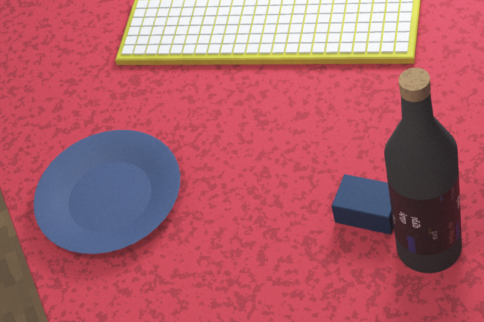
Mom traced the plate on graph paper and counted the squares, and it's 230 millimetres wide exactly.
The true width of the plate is 230 millimetres.
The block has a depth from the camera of 1434 millimetres.
